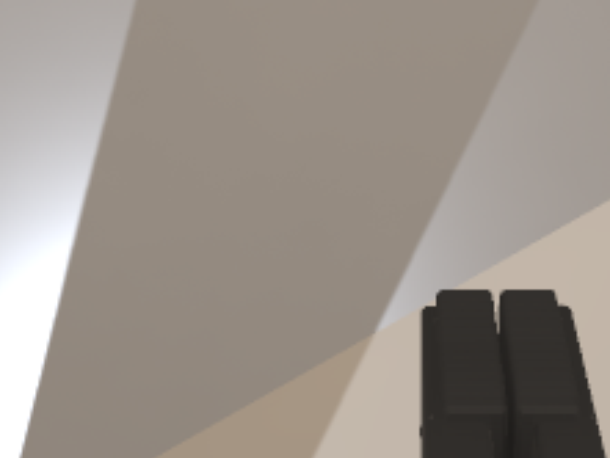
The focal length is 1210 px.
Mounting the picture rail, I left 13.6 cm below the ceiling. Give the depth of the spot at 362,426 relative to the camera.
40.3 cm.
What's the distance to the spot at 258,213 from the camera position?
36.5 cm.
